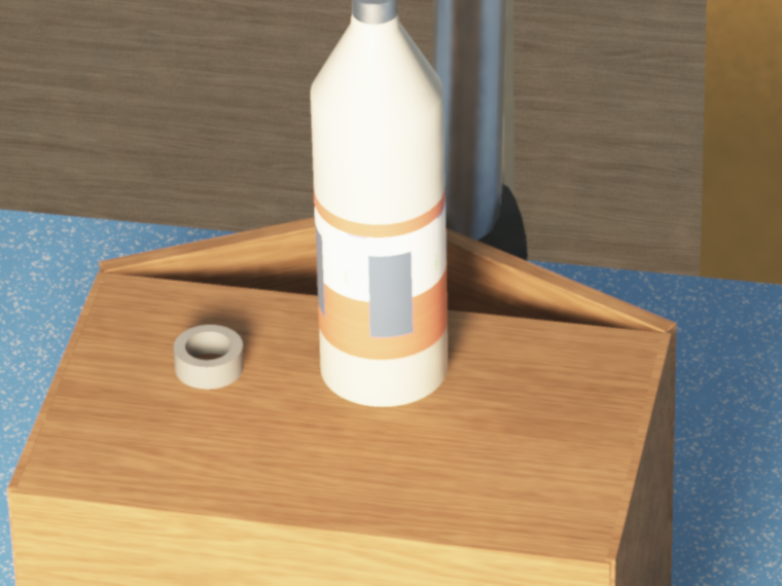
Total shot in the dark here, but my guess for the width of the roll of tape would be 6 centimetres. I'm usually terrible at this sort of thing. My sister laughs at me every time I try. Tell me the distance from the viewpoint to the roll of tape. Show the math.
Real size: about 4.7 cm
Opposite edges: (174, 356), (242, 356)
Size in the image = 242 - 174 = 68 px
Focal length: about 4520 px
Distance = focal length * real size / size in the image = 4520 * 4.7 / 68 = 312.4 cm
